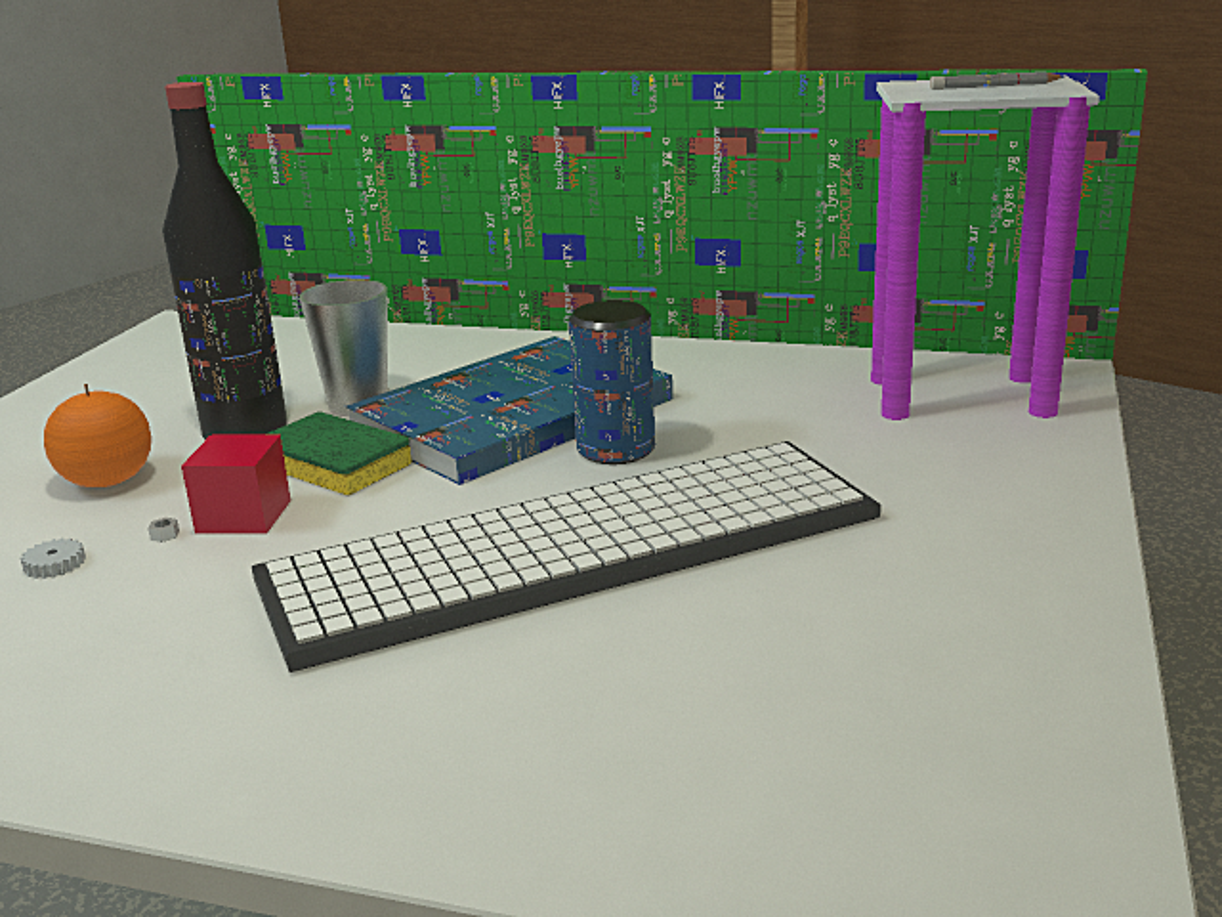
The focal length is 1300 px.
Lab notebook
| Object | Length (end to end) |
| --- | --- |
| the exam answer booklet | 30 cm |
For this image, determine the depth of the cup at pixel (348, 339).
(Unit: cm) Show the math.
Real size ≈ 11.4 cm
Edge pixels: (339, 281), (370, 395)
Size in pixels = √((370 - 339)² + (395 - 281)²) = 118 px
Depth = focal length · real size / size in pixels = 1300 · 11.4 / 118 = 125.6 cm
